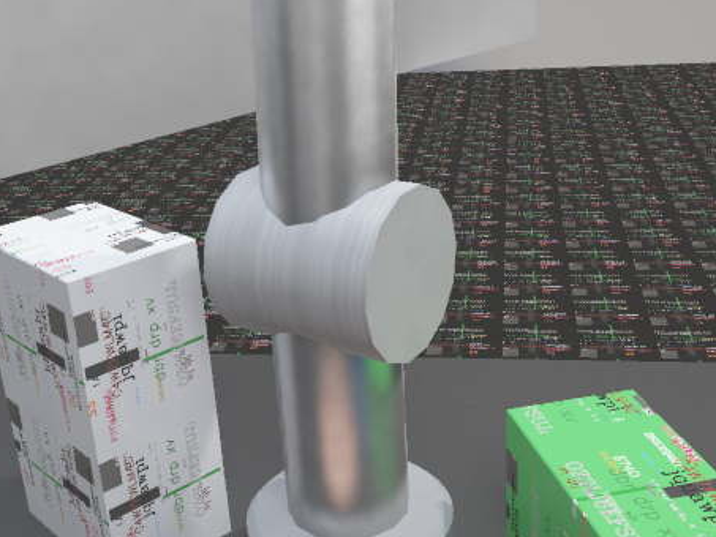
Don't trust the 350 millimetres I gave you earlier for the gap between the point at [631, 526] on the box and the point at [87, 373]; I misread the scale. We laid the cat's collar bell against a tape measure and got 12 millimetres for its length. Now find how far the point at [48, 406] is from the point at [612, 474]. Approximately 260 millimetres
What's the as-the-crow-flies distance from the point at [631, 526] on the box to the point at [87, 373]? Approximately 233 millimetres
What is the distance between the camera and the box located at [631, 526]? Approximately 381 millimetres
